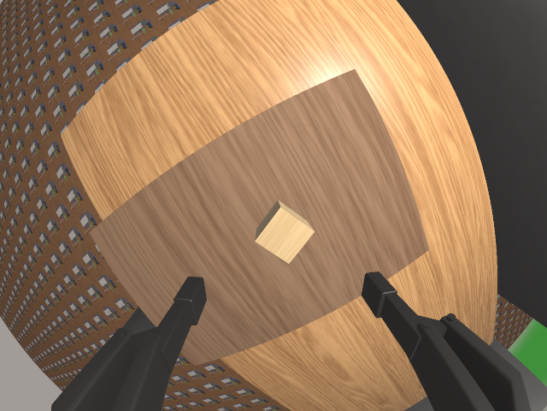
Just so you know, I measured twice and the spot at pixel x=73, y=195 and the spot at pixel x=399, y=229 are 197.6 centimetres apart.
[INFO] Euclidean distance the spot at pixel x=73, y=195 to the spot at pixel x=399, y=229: 197.6 centimetres
